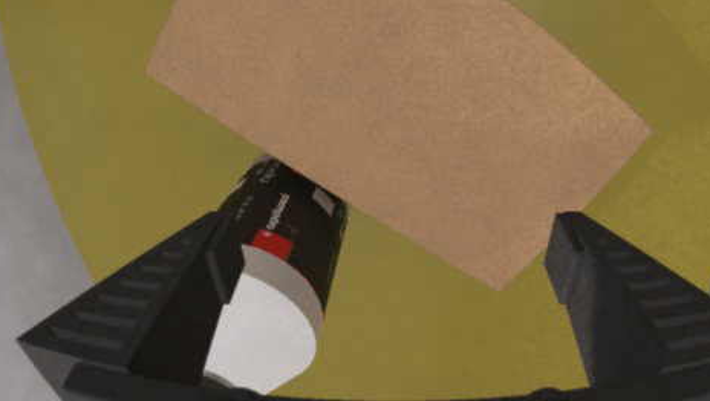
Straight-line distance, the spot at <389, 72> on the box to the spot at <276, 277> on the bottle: 0.093 meters.
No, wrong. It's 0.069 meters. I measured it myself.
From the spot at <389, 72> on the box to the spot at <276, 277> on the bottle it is 0.069 meters.
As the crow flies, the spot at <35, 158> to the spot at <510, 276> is 0.509 meters.
